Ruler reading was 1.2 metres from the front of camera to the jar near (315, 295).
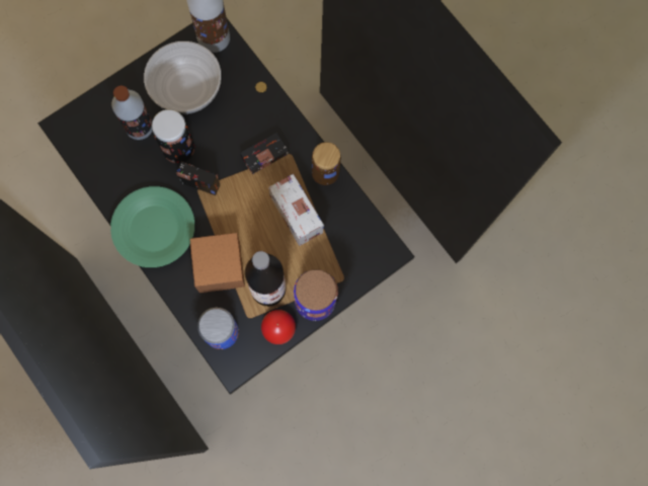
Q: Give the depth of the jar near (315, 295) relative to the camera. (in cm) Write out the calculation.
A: Depth = 120.0 cm, as given
So the depth is 120.0 cm.
